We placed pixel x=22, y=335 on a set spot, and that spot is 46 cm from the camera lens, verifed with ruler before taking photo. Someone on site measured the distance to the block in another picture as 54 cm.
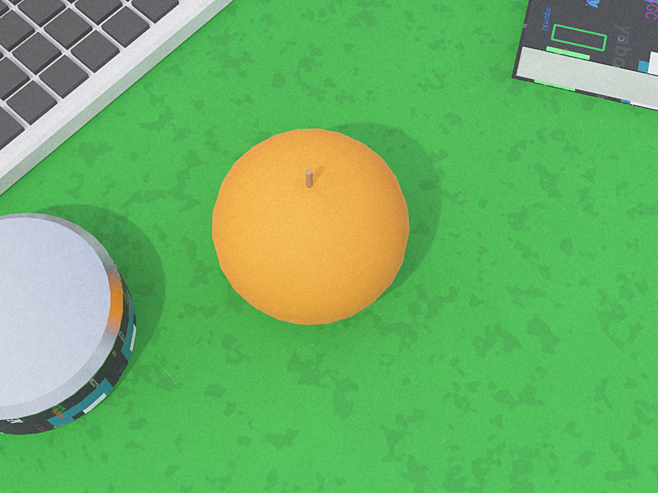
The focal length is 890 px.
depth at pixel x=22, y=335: 46 cm
